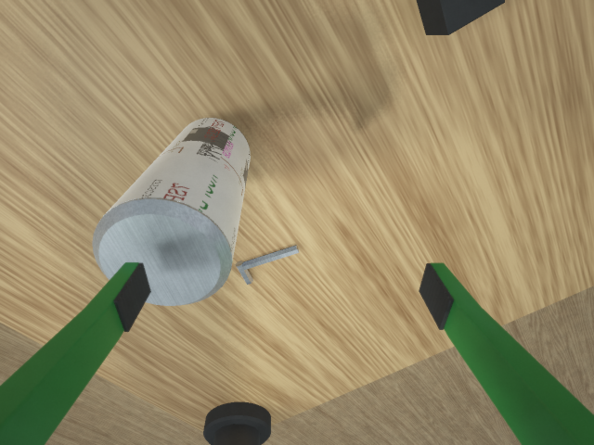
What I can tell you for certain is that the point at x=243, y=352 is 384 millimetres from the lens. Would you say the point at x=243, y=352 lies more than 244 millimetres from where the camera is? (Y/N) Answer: Y
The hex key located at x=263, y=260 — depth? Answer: 303 millimetres
